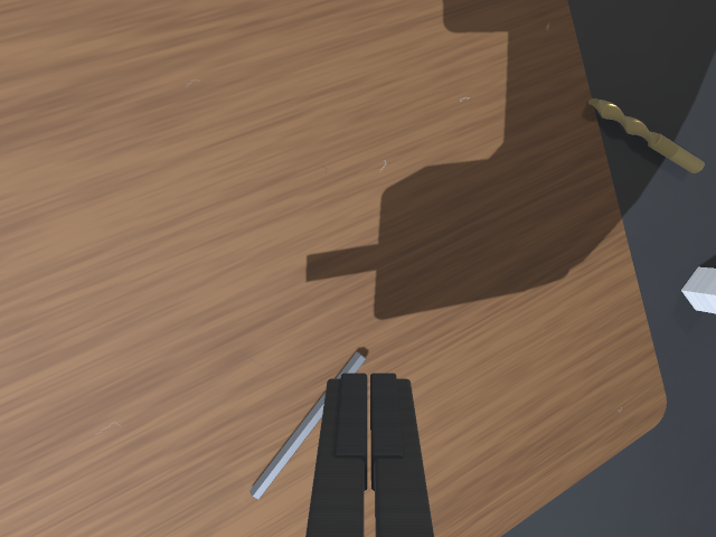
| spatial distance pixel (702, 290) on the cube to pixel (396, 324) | 204 mm |
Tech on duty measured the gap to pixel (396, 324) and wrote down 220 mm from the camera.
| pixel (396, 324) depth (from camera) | 220 mm |
